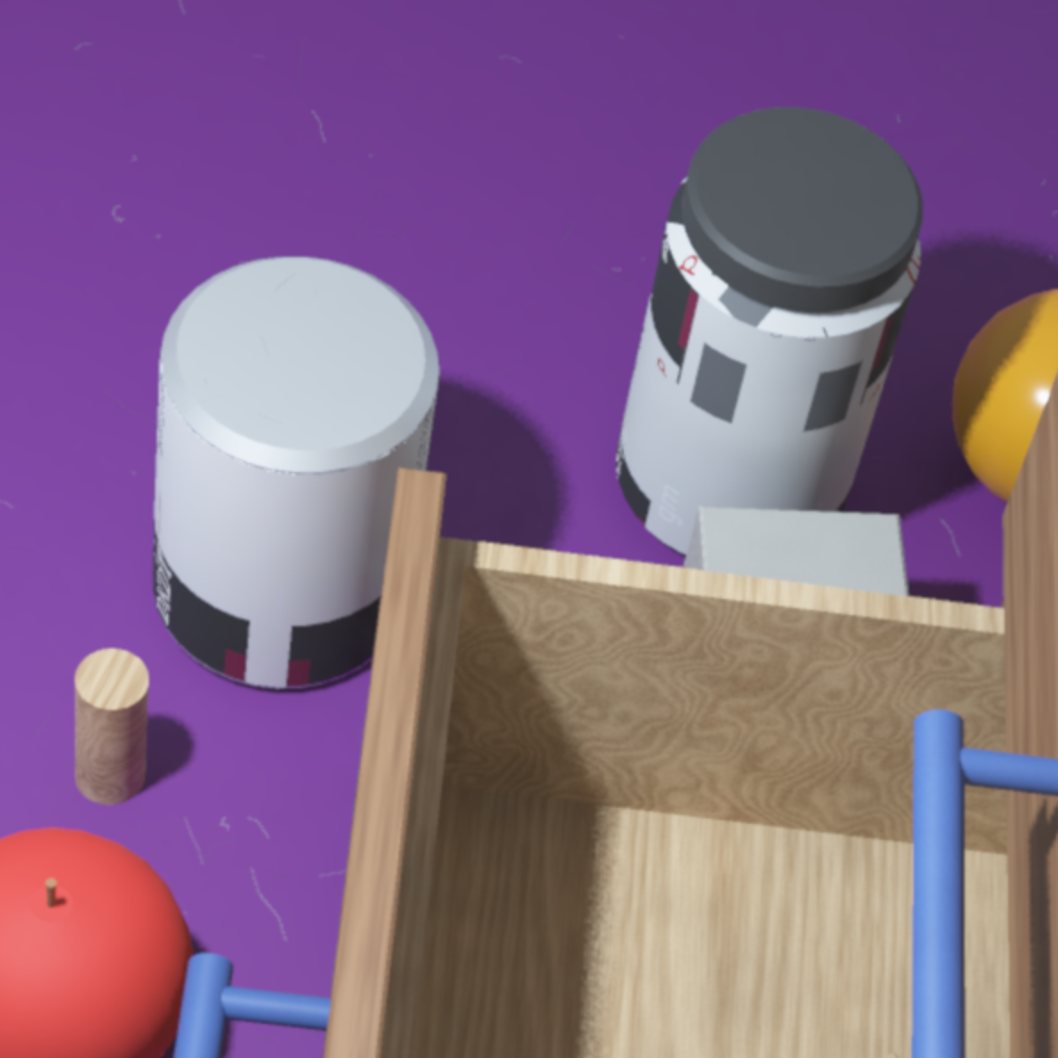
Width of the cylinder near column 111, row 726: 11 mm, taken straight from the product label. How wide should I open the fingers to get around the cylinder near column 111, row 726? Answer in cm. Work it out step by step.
Physical size = 1.1 cm, as given
There's nothing to calculate: the width is 1.1 cm.
